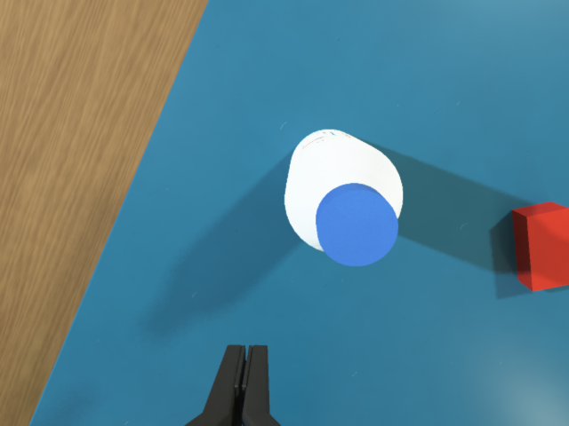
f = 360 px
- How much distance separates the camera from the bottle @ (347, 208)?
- Estimated at 13.2 cm.
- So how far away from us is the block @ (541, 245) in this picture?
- Its depth is about 26.6 cm.
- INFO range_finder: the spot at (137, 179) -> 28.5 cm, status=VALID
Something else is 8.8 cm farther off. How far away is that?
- That comes to 37.3 cm.
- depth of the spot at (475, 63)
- It's 25.2 cm away.
